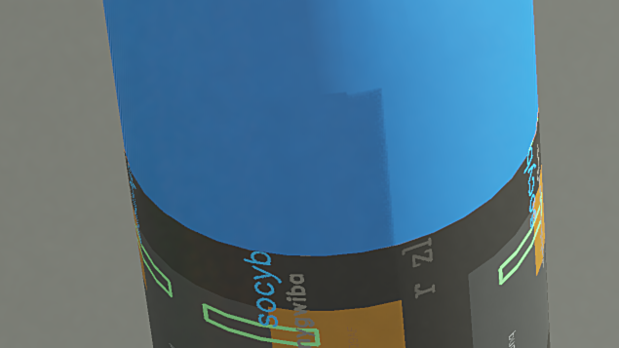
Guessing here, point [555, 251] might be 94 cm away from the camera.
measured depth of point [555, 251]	83 cm.
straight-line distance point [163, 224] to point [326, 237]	3 cm.
